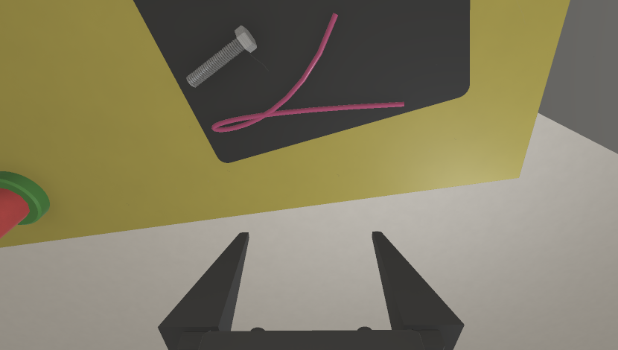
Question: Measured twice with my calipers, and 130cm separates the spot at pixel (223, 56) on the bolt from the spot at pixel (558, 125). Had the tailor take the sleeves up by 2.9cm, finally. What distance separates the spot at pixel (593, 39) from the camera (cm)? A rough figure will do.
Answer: approximately 44cm

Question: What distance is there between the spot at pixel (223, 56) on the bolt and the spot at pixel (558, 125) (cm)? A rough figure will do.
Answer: 130cm

